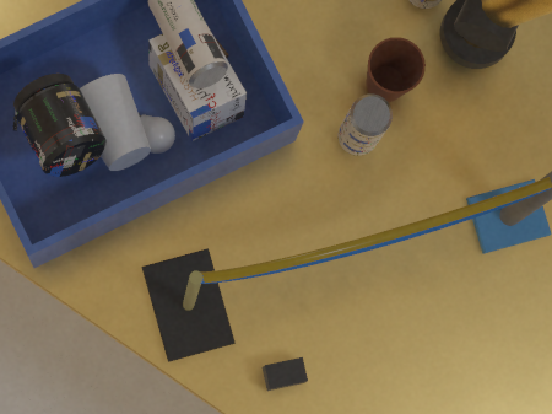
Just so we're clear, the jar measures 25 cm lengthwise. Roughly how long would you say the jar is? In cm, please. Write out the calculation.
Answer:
Physical span: about 25.0 cm, as given
So the length is 25.0 cm.
